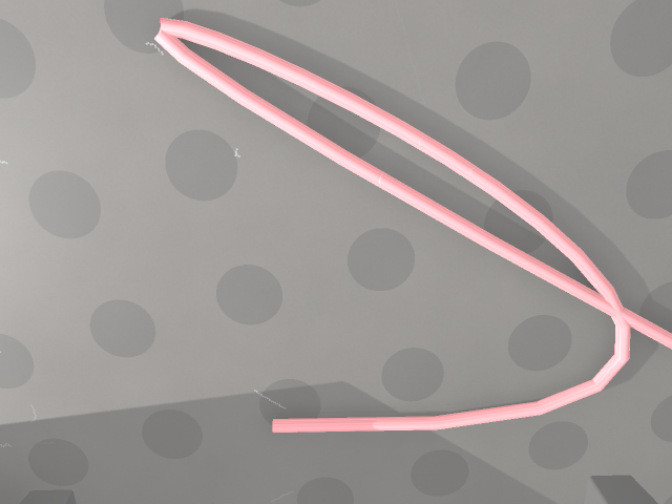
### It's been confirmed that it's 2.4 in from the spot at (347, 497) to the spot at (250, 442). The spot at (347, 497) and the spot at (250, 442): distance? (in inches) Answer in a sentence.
I get 2.4 in.

